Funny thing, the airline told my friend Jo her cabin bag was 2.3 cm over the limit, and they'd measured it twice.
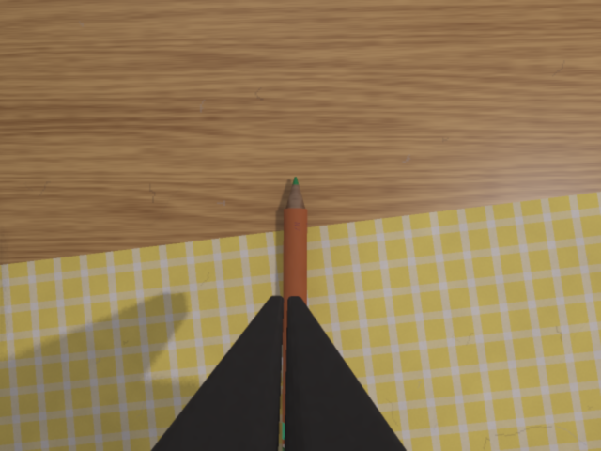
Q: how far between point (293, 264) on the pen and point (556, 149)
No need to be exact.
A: Roughly 12 cm in a straight line.
